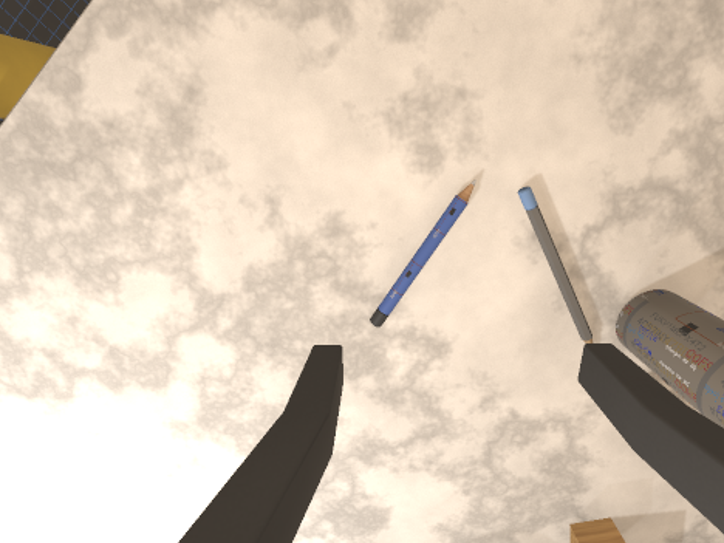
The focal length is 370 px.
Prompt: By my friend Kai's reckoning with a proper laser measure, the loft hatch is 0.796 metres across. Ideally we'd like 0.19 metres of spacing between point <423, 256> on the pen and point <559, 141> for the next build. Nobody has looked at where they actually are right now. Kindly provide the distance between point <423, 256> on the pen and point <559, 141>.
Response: approximately 0.115 metres

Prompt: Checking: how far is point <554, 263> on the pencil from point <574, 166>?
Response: approximately 0.066 metres

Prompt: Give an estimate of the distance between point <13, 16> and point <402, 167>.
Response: approximately 1.052 metres

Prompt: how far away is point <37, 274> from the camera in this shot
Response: approximately 0.274 metres

